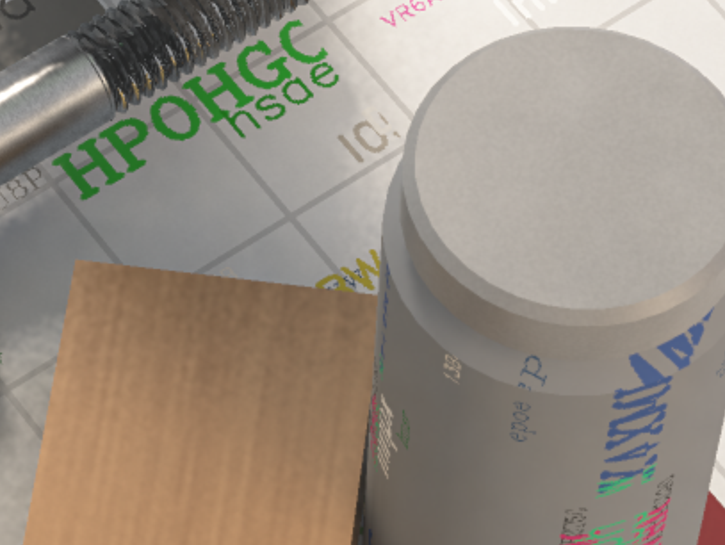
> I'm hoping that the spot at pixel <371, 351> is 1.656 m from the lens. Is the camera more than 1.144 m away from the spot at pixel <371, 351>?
No.
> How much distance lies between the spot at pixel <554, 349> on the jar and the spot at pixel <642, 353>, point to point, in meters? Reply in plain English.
The distance from the spot at pixel <554, 349> on the jar to the spot at pixel <642, 353> is 0.016 m.
